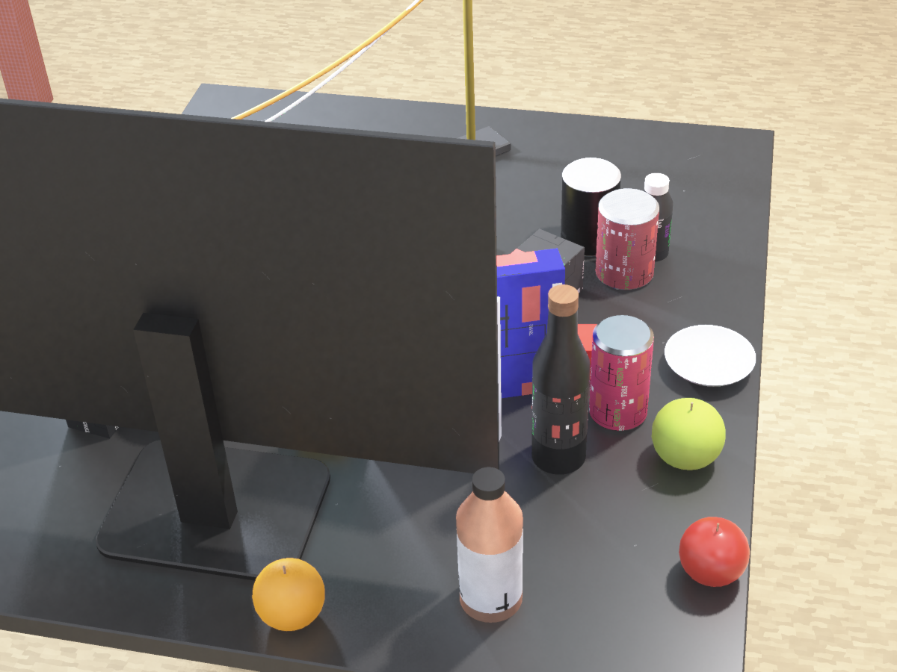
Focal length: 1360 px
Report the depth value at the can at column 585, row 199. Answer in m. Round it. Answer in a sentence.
It's 1.7 m away.
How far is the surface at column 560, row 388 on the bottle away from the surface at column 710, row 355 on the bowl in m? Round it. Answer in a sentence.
That's roughly 0.3 m.
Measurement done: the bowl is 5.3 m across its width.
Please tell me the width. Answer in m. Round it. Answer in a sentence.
It looks closer to 0.1 m, so I'd double-check that 5.3 m.
